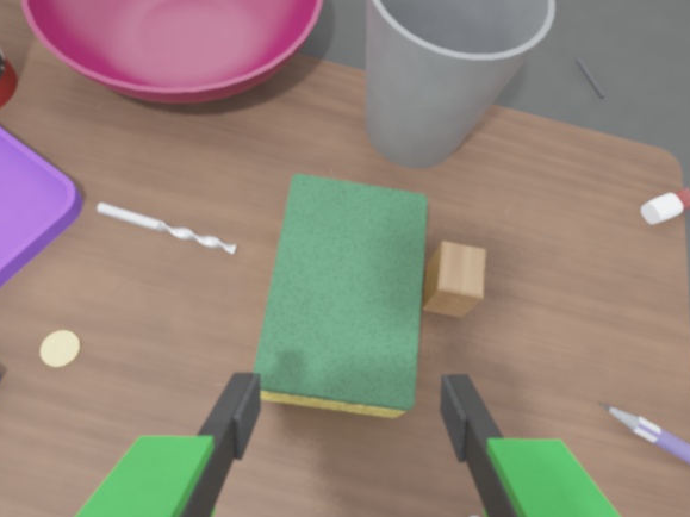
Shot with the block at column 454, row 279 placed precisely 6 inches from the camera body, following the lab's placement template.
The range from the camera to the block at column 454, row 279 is 6 inches.
